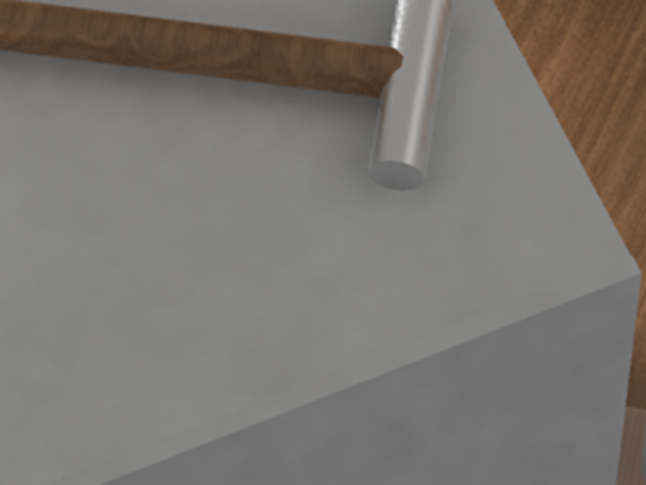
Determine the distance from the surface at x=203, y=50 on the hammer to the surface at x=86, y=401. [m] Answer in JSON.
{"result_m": 0.18}
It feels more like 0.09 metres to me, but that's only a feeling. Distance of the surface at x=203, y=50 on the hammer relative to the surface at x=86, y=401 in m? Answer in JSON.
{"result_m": 0.18}
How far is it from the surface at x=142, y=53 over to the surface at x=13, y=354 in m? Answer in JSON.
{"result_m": 0.16}
